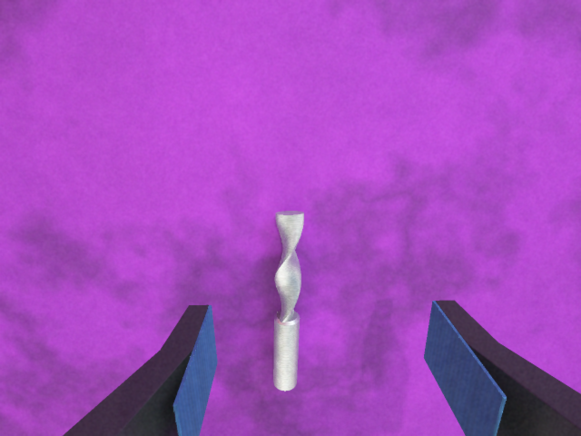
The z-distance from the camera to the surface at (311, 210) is 0.124 m.
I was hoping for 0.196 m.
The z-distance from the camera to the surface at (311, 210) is 0.124 m.
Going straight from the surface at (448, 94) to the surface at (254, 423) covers 0.165 m.
